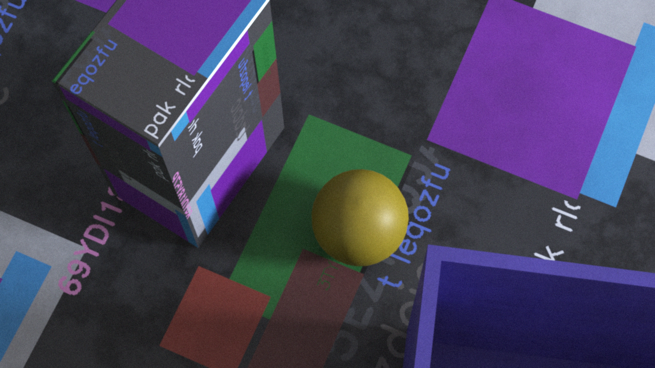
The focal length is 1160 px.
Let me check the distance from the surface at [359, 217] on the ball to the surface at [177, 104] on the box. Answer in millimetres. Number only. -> 143
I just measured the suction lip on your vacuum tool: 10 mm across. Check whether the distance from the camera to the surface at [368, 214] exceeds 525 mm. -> Yes
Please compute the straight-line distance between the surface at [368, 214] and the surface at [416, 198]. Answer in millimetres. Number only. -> 70
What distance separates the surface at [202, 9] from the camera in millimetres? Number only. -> 572
